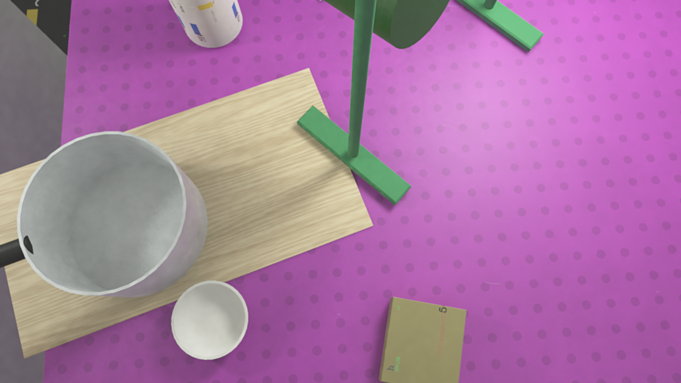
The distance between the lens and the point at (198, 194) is 0.58m.
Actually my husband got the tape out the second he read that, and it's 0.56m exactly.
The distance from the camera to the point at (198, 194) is 0.56m.
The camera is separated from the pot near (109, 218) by 0.57m.
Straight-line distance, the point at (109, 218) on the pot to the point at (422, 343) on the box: 0.38m.
